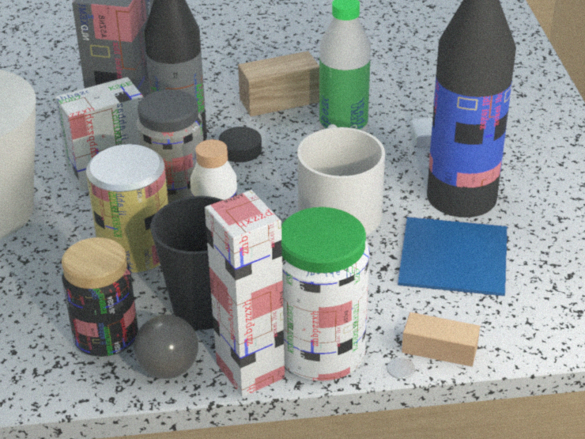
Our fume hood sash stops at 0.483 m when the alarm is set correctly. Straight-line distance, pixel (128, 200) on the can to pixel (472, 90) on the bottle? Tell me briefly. approx 0.346 m
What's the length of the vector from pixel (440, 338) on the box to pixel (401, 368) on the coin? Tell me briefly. About 0.045 m.
